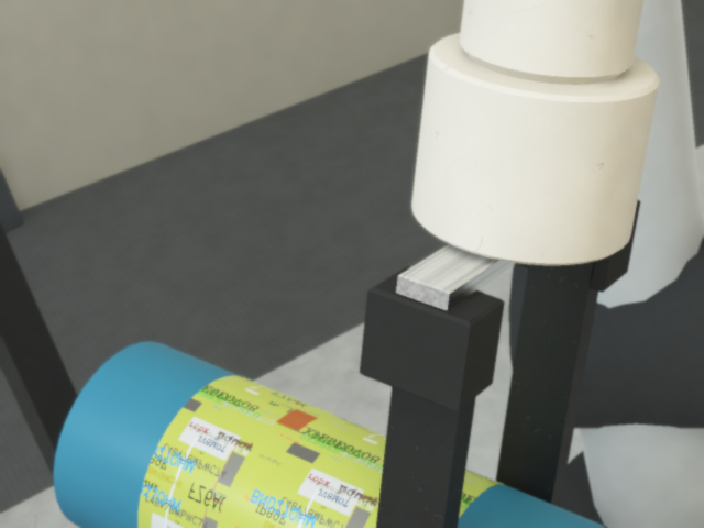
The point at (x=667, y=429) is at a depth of 78 cm.
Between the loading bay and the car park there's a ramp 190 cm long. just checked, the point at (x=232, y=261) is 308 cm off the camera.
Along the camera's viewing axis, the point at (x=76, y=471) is 50 cm out.
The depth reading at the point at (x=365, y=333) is 38 cm.
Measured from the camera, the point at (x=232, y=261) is 308 cm away.
